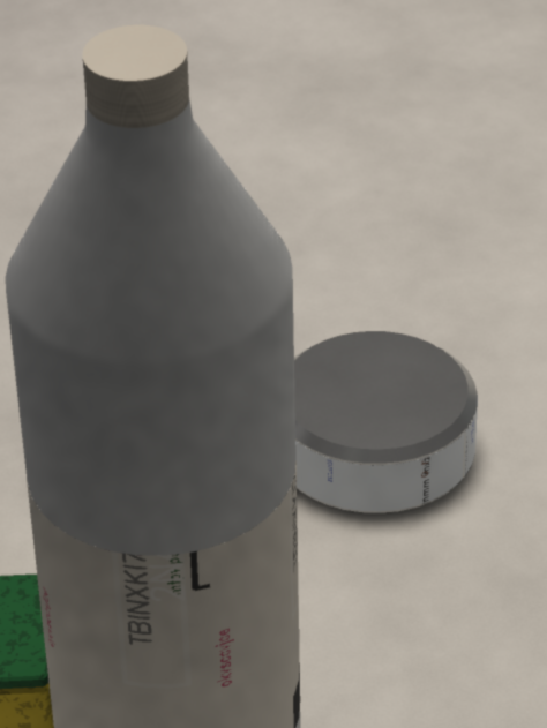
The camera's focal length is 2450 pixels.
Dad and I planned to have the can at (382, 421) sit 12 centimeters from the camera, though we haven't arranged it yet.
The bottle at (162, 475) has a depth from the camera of 74 centimeters.
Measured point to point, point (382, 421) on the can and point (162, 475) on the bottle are 27 centimeters apart.
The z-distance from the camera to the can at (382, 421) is 100 centimeters.
